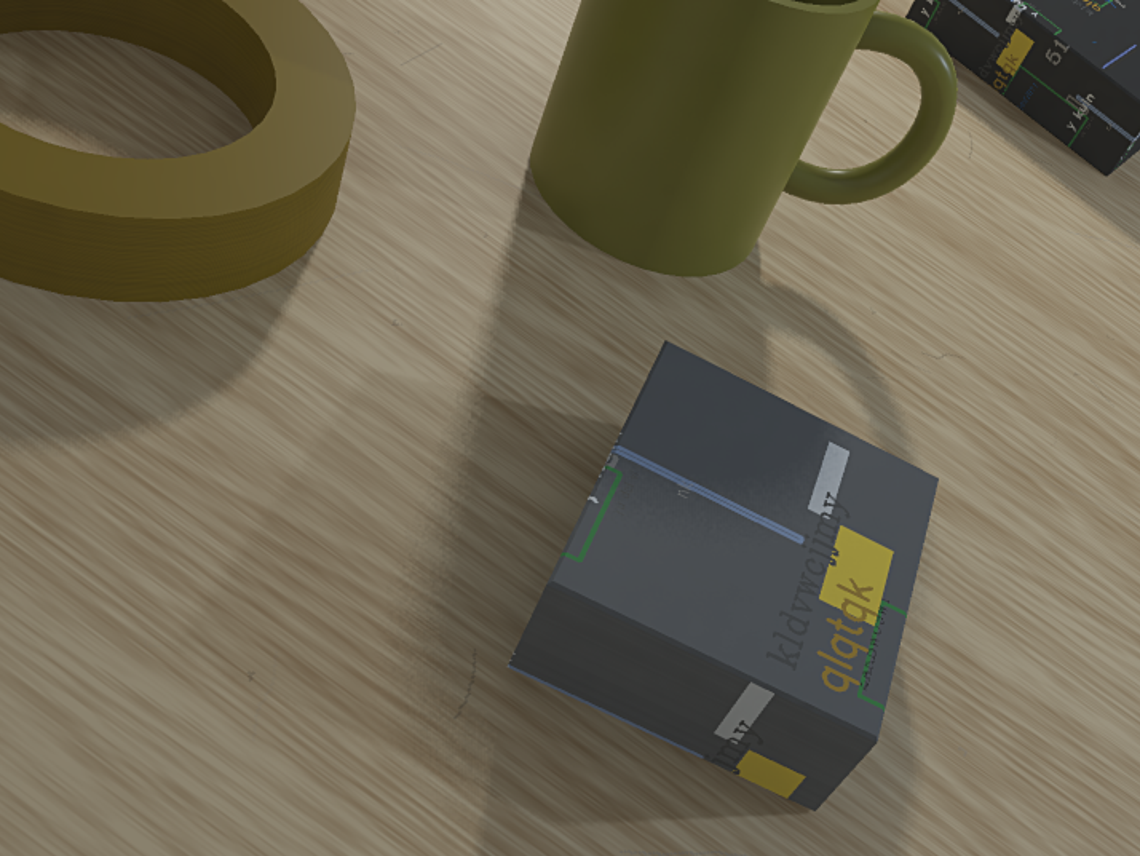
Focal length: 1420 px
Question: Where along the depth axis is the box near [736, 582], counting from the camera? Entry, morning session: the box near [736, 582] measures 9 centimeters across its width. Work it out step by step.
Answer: True size ≈ 9.0 cm (as stated)
Edges: (587, 504), (896, 652)
Apparent size = √((896 - 587)² + (652 - 504)²) = 343 px
Distance = focal length × true size / apparent size = 1420 × 9.0 / 343 = 37.3 cm
